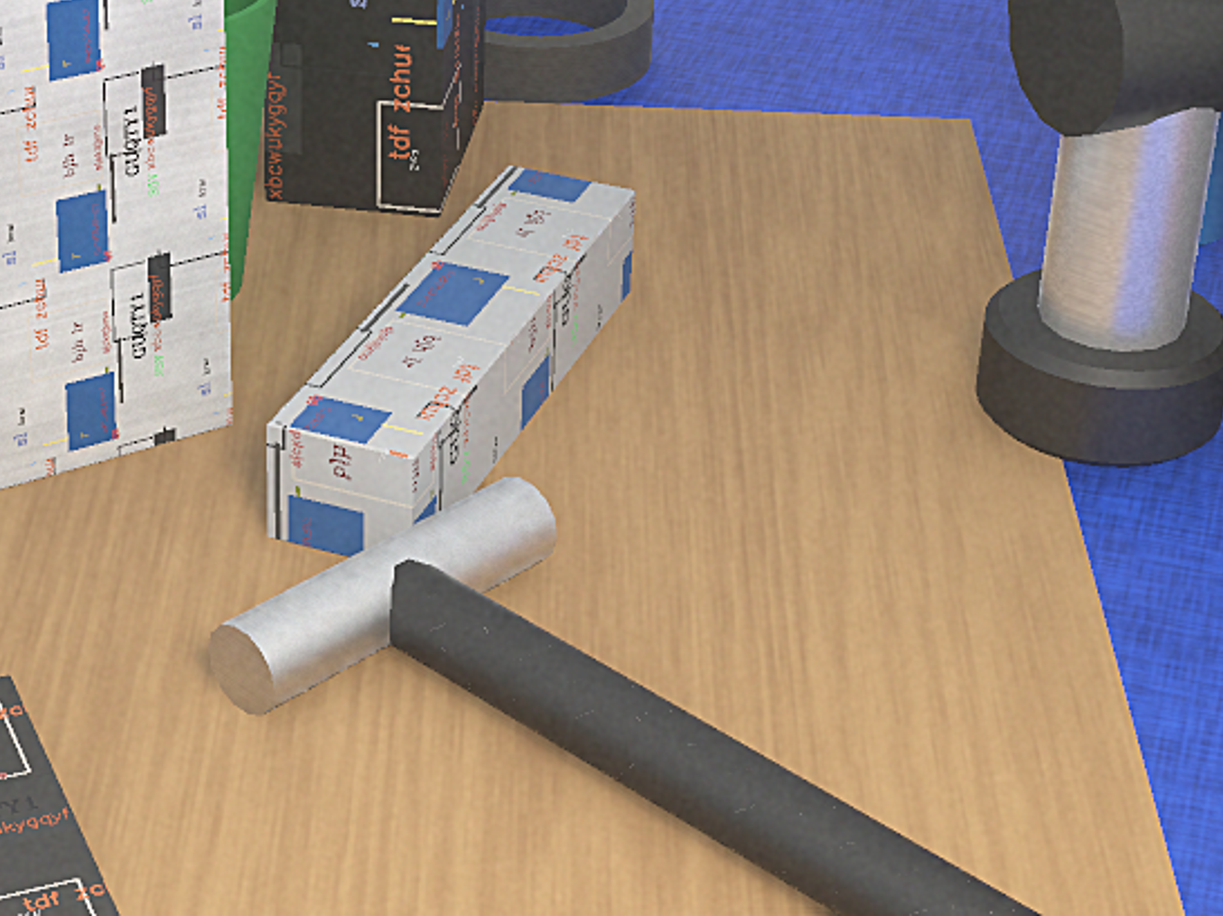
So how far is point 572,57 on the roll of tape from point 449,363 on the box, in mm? 288 mm
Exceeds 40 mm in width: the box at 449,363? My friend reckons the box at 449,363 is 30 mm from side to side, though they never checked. Yep
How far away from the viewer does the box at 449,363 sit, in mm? 894 mm
